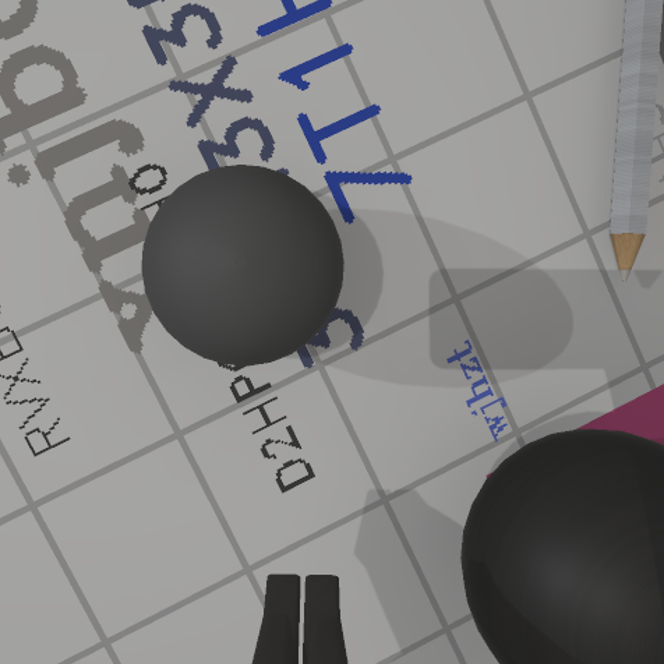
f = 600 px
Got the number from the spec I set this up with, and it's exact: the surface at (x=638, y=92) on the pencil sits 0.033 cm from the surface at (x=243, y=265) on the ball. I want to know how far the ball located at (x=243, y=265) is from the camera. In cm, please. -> The camera is 10 cm from the ball located at (x=243, y=265).
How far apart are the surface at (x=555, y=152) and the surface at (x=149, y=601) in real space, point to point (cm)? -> Close to 14.6 cm.
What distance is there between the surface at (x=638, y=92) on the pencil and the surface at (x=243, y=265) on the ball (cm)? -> That 0.033 cm doesn't fit this picture. I'd estimate 10.4 cm.
